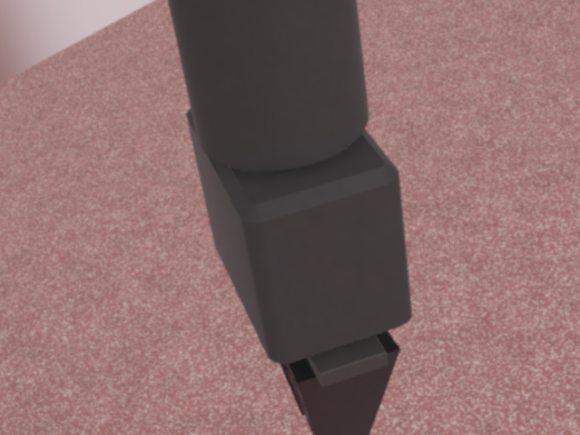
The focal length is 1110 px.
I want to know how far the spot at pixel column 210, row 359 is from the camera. 2258 mm
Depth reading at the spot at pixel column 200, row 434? 2062 mm
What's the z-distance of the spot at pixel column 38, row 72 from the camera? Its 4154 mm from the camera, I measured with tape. 4154 mm
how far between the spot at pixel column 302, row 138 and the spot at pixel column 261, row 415 1791 mm
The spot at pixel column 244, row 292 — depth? 354 mm
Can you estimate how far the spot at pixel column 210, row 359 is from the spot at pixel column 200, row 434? 226 mm
